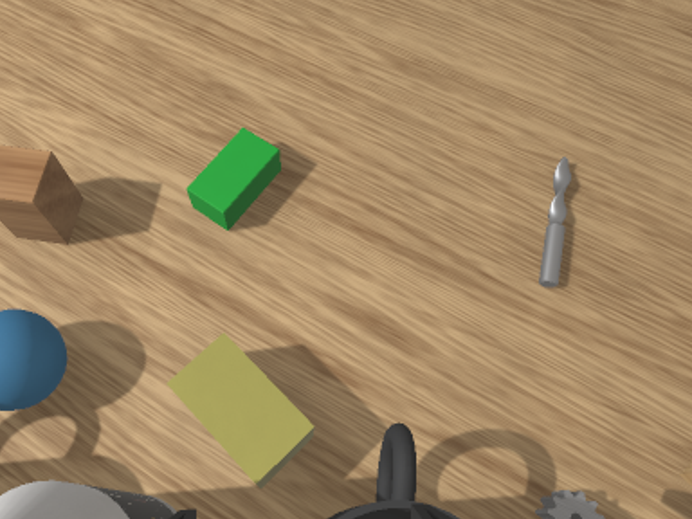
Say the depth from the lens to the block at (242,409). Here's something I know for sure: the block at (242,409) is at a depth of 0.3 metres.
0.3 metres
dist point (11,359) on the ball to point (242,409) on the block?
~0.127 metres
